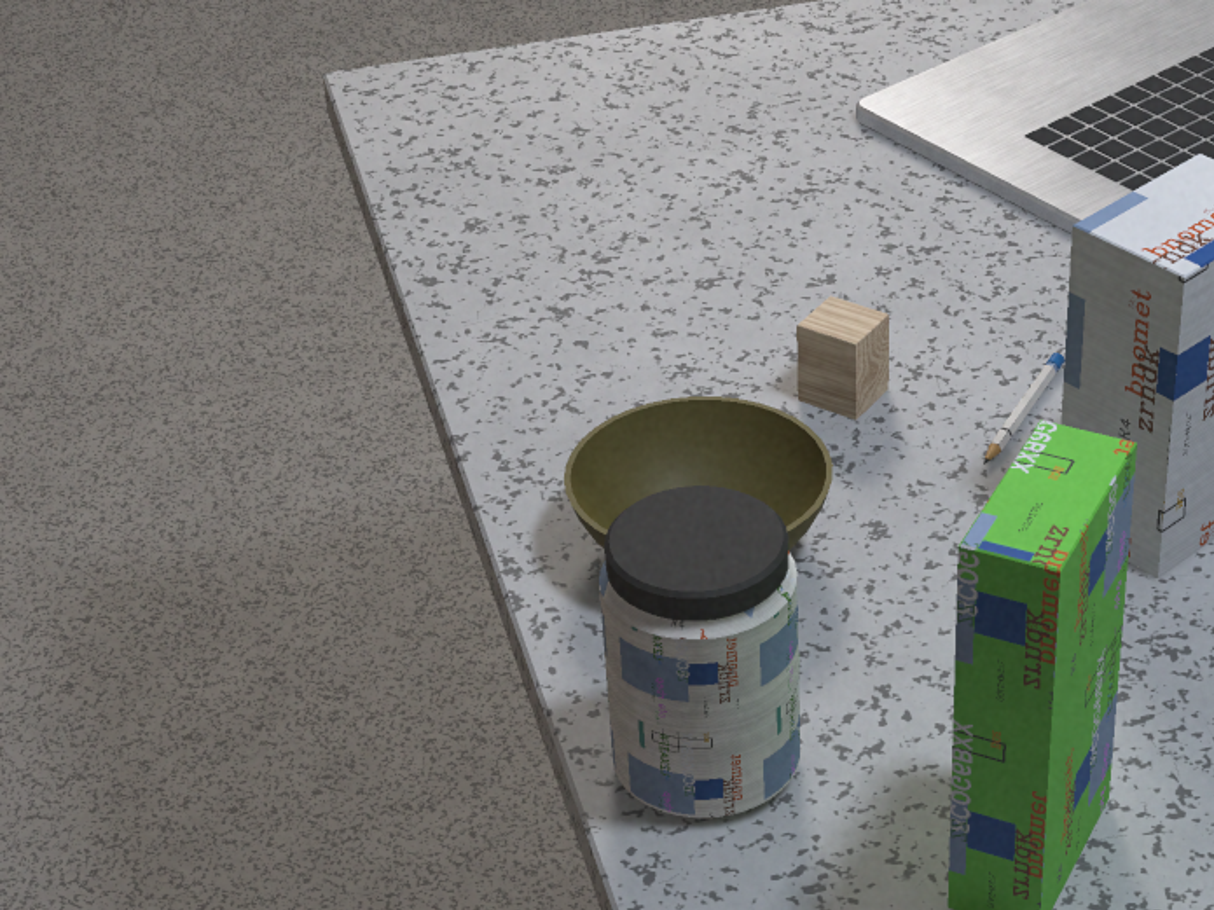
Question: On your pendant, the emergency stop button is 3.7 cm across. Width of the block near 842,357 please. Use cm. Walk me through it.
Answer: Distance from the camera ≈ 132.4 cm
Endpoints: (797, 357), (888, 357)
Size in pixels = 888 - 797 = 91 px
Focal length ≈ 2630 px
Actual size = distance from the camera · size in pixels / focal length = 132.4 · 91 / 2630 = 4.6 cm
